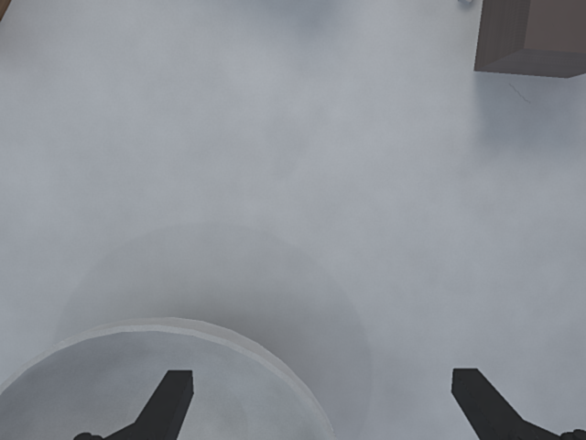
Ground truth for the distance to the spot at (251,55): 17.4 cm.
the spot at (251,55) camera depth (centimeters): 17.4
